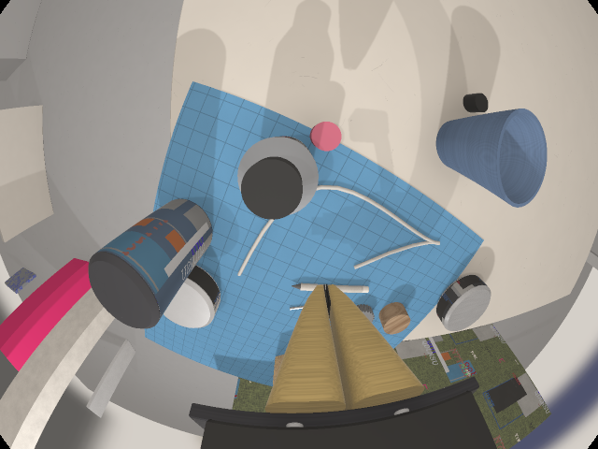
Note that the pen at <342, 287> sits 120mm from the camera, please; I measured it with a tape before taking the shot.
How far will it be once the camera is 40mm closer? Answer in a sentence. That would be 80mm.
